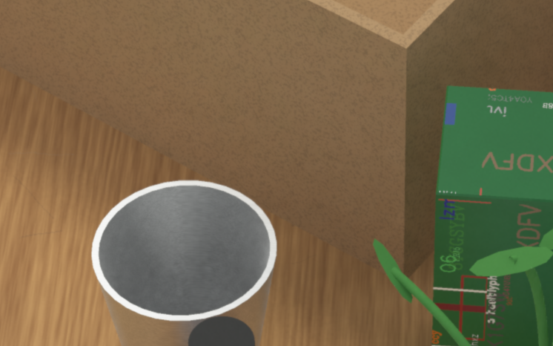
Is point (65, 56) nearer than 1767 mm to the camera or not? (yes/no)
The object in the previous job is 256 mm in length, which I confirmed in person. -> Yes.
